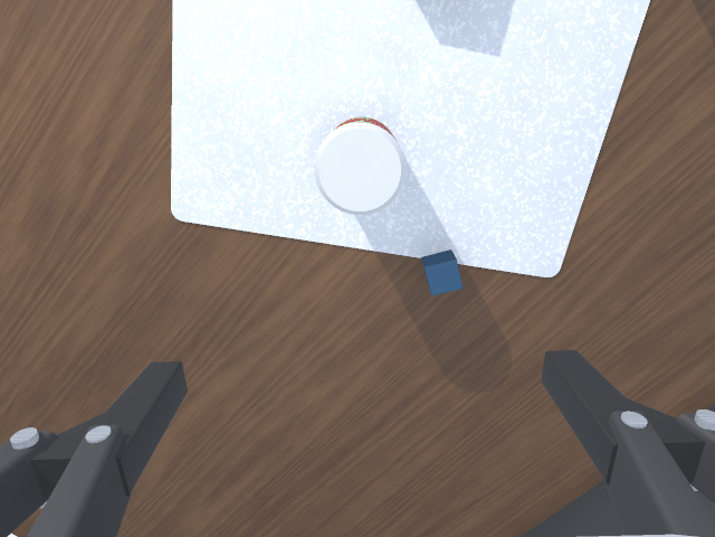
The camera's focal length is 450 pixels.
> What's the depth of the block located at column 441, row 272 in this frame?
472 mm
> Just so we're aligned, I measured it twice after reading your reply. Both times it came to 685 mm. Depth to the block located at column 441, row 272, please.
685 mm
